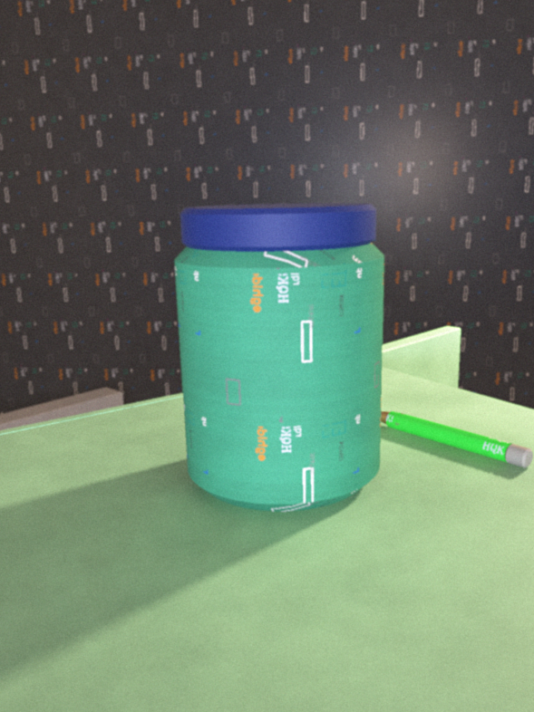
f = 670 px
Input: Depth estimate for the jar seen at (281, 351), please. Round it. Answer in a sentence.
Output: That's 9 in.
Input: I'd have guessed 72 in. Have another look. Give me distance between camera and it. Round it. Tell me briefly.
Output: 9 in.
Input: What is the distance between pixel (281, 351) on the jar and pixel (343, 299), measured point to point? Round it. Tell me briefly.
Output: approx 1 in
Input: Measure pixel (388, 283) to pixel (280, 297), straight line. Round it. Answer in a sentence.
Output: It's about 97 in.
